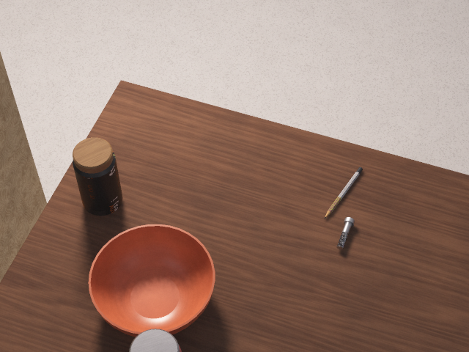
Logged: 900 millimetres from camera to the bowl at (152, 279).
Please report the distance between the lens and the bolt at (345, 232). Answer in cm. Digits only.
93

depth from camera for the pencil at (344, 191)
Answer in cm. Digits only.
97

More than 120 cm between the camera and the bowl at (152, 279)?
no

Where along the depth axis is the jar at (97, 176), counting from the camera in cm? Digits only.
89

